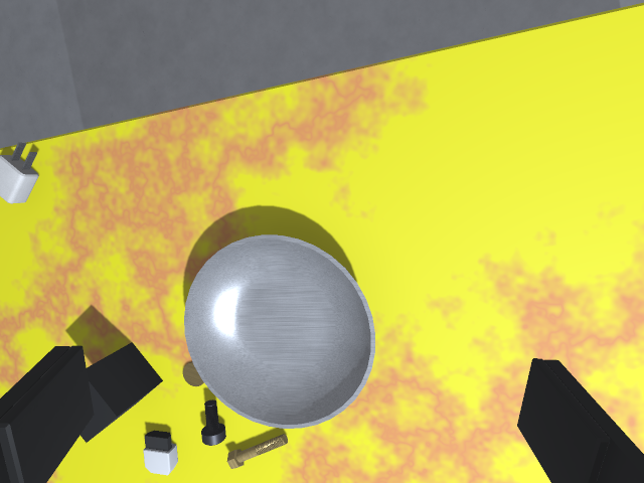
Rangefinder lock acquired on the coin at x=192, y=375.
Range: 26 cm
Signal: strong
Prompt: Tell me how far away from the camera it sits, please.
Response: 26 cm.

